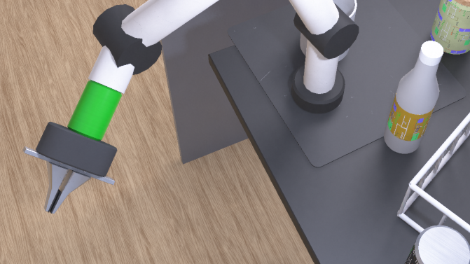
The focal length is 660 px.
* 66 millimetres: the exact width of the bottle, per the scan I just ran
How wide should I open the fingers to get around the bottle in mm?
66

